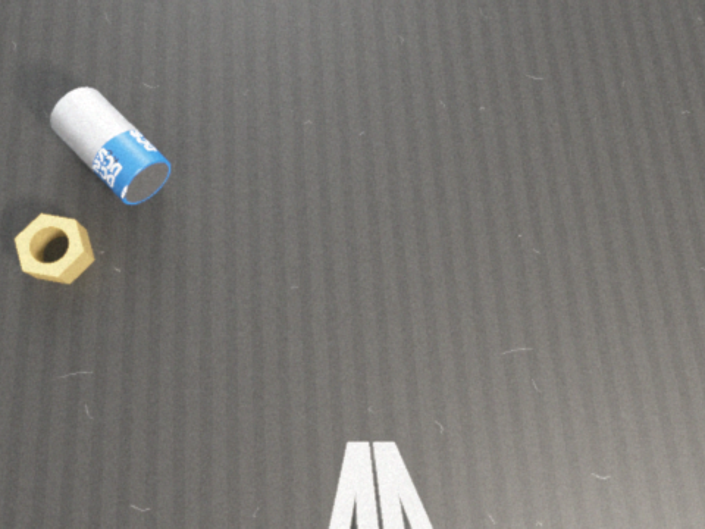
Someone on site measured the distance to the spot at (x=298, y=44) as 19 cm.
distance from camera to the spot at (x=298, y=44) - 19 cm
